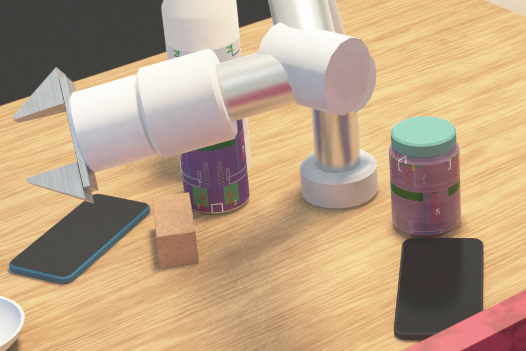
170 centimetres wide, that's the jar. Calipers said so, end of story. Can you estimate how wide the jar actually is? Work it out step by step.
170 centimetres can't be right, so I'll go by the picture.
Depth ~ 137.7 cm
Edges: (390, 178), (460, 175)
Span in pixels = sqrt((460 - 390)**2 + (178 - 175)**2) = 70 px
Focal length ~ 1450 px
True span = depth * span in pixels / focal length = 137.7 * 70 / 1450 = 6.6 cm
